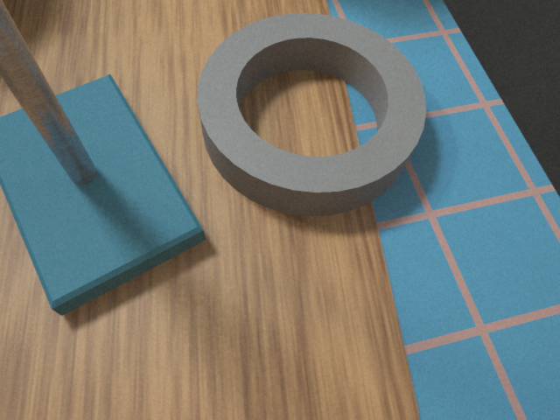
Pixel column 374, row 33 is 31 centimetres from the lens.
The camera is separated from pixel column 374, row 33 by 31 centimetres.
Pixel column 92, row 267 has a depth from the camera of 23.9 centimetres.
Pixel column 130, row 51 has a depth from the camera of 33.2 centimetres.
